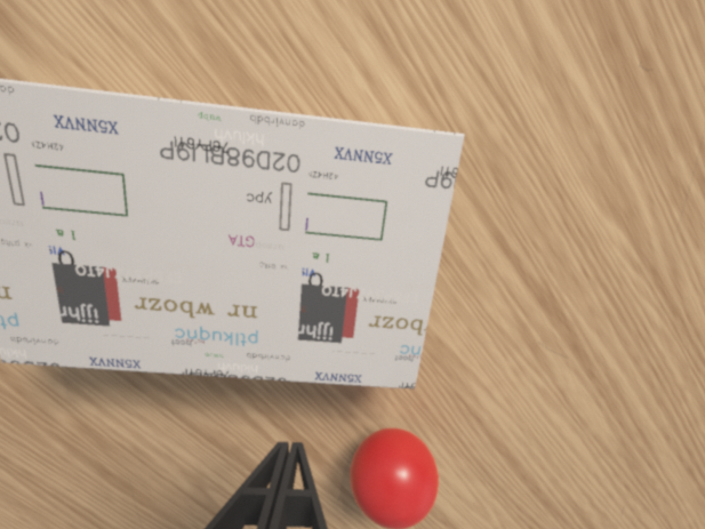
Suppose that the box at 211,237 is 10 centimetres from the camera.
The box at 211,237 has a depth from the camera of 10 centimetres.
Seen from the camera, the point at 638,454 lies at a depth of 17.5 centimetres.
